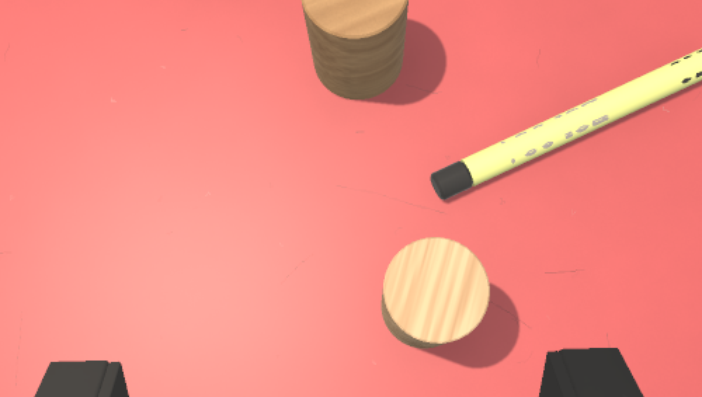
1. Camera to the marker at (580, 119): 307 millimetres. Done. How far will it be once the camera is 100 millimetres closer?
207 millimetres
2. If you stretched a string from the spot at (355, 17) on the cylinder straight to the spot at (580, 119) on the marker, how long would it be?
107 millimetres
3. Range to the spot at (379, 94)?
325 millimetres
